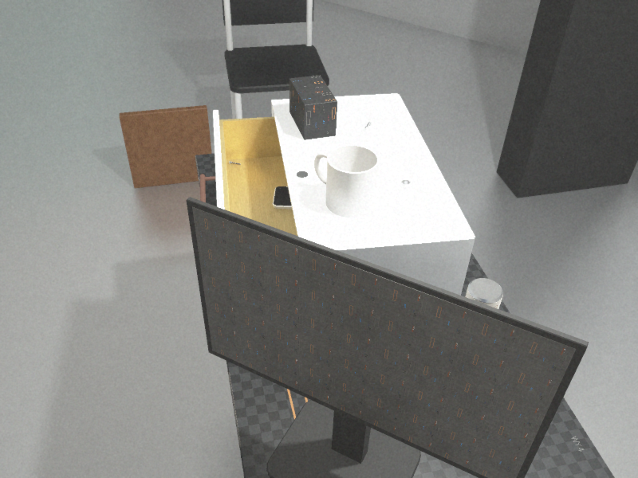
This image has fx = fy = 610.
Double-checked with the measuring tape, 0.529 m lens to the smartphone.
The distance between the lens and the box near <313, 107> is 1.196 m.
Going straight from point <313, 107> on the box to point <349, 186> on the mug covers 0.261 m.
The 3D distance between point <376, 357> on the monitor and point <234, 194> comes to 0.628 m.
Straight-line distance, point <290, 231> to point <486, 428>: 0.584 m.
